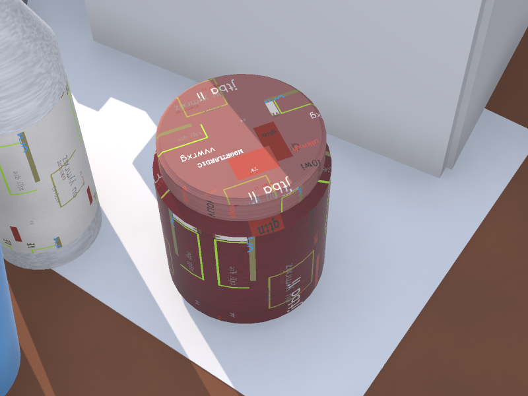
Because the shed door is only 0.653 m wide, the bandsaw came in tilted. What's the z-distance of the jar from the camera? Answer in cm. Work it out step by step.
True span: about 7.2 cm
Endpoints: (157, 198), (329, 198)
Apparent span = 329 - 157 = 172 px
Focal length: about 920 px
Distance from the camera = focal length * true span / apparent span = 920 * 7.2 / 172 = 38.5 cm
